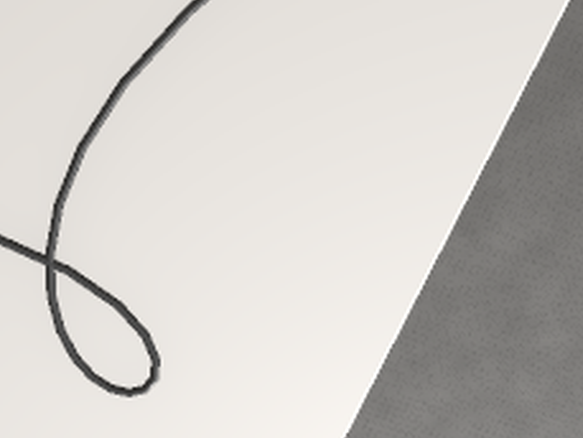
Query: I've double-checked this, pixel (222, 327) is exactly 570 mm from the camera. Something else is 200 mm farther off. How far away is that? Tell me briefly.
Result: That would be 770 mm.
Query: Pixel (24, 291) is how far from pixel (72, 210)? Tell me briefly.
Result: I get 58 mm.
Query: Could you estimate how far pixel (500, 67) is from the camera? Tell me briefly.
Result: 555 mm from the camera.
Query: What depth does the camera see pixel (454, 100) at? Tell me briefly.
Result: The depth is 556 mm.
